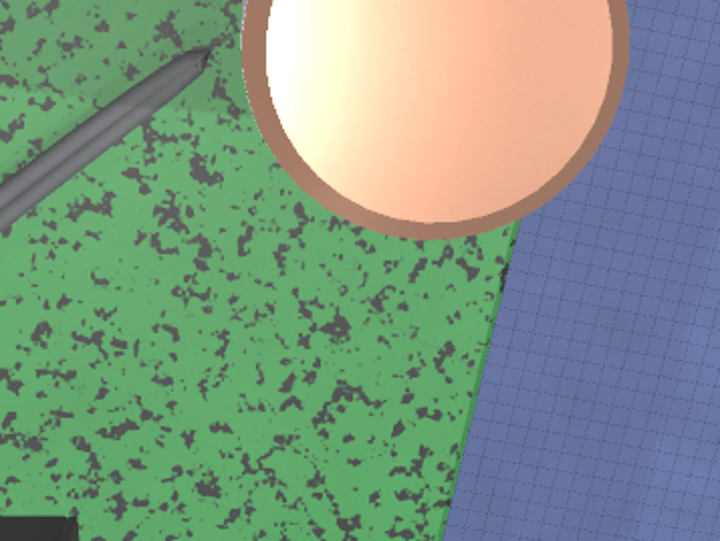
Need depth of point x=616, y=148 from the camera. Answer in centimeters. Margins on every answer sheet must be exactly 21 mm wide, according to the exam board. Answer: around 104.5 centimeters
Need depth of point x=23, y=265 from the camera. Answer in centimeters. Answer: around 36.5 centimeters
